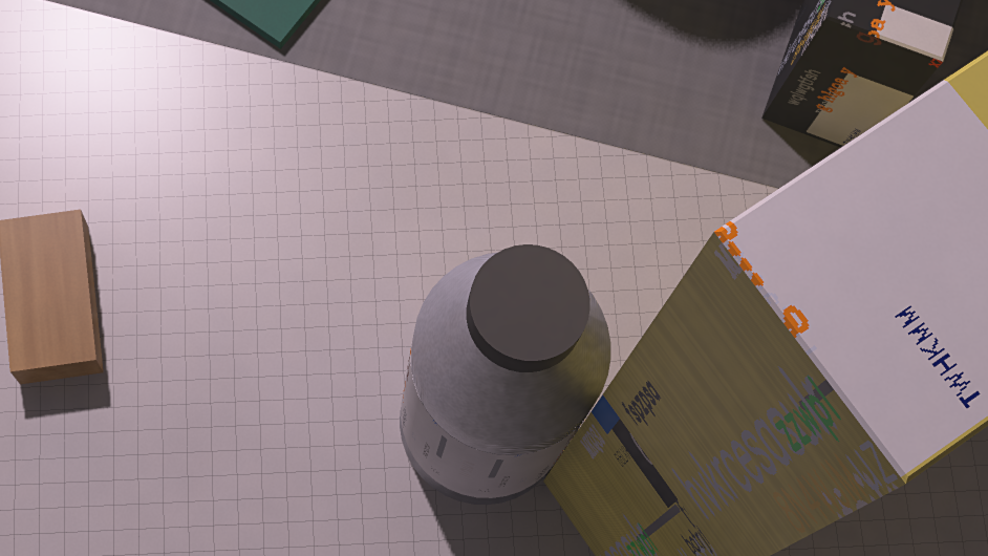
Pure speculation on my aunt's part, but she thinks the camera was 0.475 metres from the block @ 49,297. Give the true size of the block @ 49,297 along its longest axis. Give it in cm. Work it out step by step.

Distance from the camera ≈ 58.5 cm
Endpoints: (40, 215), (57, 379)
Apparent size = √((57 - 40)² + (379 - 215)²) = 165 px
Focal length ≈ 1770 px
Actual size = distance from the camera · apparent size / focal length = 58.5 · 165 / 1770 = 5.5 cm
